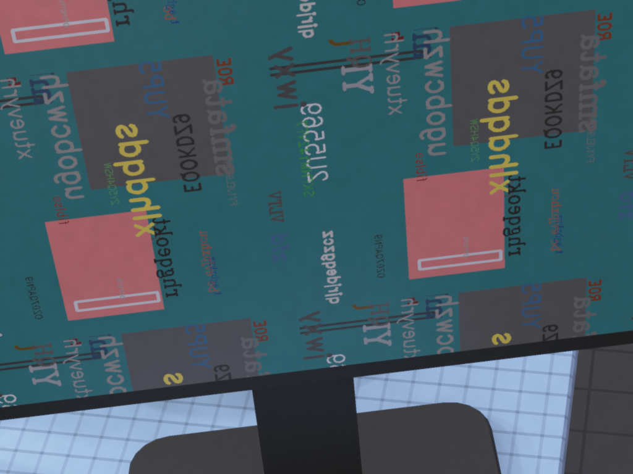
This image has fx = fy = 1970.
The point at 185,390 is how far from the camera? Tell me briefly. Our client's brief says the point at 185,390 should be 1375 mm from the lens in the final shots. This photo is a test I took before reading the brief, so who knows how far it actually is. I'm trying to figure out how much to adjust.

Along the camera's viewing axis, the point at 185,390 is 1039 mm out.

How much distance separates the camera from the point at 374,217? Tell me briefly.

In camera coordinates, the point at 374,217 has a depth of 964 mm.

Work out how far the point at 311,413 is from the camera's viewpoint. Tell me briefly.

The distance between the lens and the point at 311,413 is 1077 mm.

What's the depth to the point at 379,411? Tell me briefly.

The point at 379,411 is at a depth of 1198 mm.

